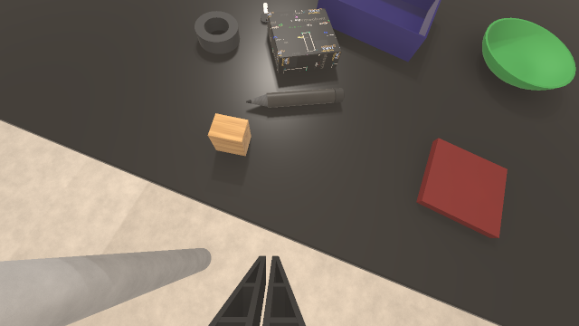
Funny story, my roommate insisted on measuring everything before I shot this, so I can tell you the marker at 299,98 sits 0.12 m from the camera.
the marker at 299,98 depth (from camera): 0.12 m.
